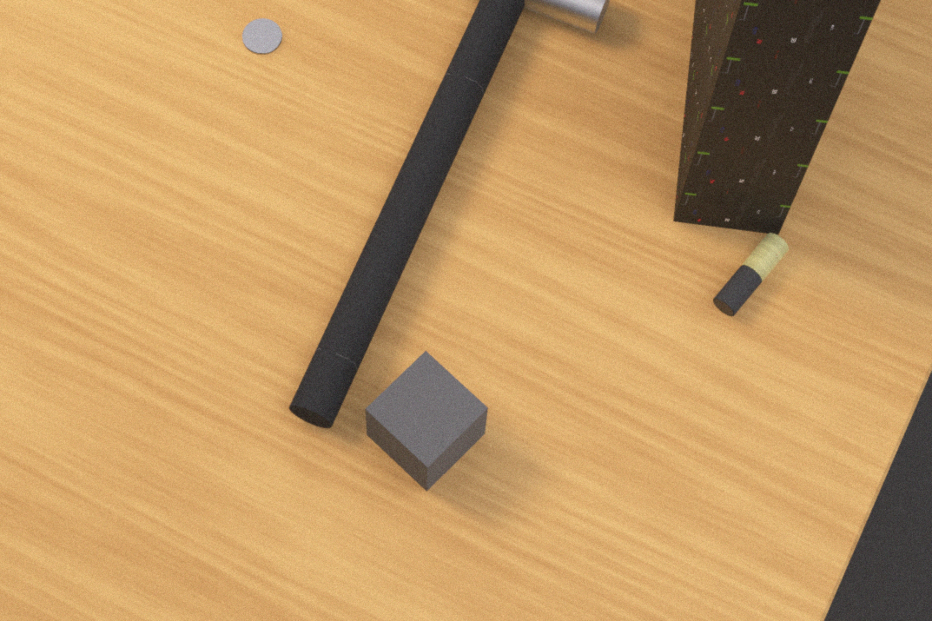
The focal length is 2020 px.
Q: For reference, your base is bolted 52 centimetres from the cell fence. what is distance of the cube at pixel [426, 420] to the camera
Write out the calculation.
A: Actual size ~ 5.5 cm
Opposite edges: (389, 456), (462, 383)
Size in pixels = sqrt((462 - 389)**2 + (456 - 383)**2) = 103 px
Distance = focal length * actual size / size in pixels = 2020 * 5.5 / 103 = 107.9 cm
